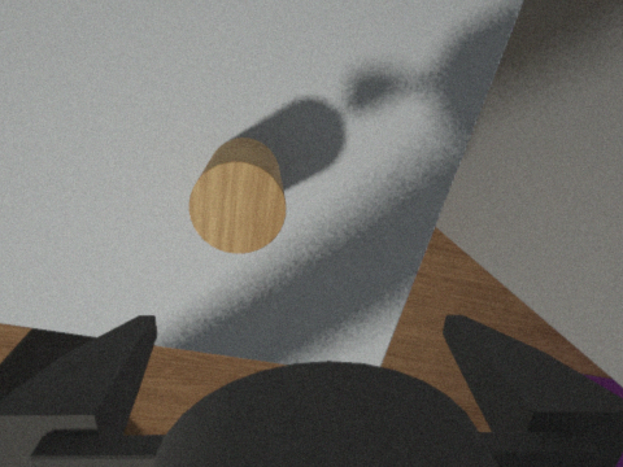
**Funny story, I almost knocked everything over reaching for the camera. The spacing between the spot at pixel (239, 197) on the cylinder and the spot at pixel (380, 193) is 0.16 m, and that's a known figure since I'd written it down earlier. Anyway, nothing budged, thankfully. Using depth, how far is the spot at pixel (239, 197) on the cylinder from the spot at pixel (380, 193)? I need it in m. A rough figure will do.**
0.16 m

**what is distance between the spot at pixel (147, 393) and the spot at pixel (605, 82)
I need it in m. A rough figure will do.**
about 1.84 m

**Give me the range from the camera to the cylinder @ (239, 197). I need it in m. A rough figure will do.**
about 0.24 m

